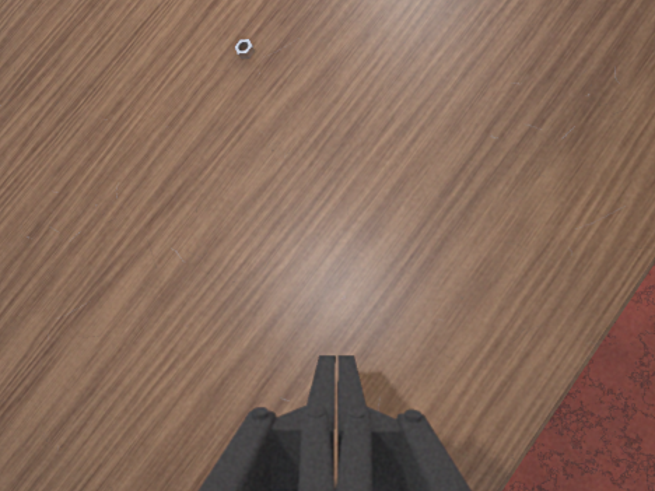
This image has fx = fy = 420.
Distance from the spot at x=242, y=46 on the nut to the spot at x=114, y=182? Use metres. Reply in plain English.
The distance is about 0.113 m.
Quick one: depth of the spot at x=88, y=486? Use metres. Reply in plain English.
0.207 m.
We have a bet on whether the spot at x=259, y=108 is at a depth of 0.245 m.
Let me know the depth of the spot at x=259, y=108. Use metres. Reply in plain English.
Depth: 0.241 m.
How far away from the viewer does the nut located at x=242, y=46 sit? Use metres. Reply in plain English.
I'd estimate 0.253 m.
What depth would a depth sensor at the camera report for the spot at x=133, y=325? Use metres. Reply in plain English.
Close to 0.224 m.
